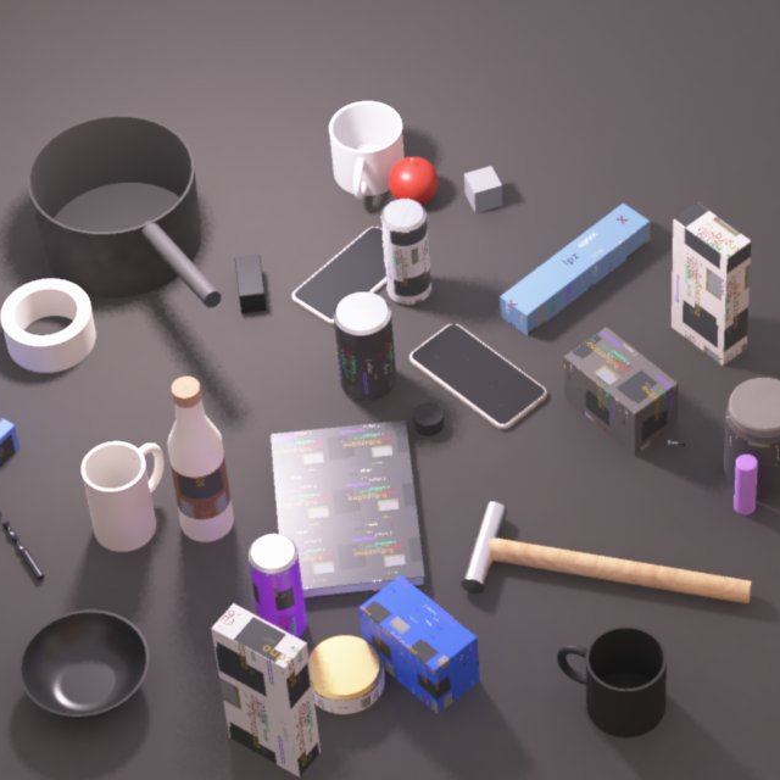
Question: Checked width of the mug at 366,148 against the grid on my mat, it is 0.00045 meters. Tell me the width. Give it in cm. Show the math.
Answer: 0.00045 meters can't be right, so I'll go by the picture.
Distance ≈ 380.8 cm
Endpoints: (332, 153), (402, 146)
Size in pixels = √((402 - 332)² + (153 - 146)²) = 70 px
Focal length ≈ 3120 px
Physical size = distance × size in pixels / focal length = 380.8 × 70 / 3120 = 8.5 cm
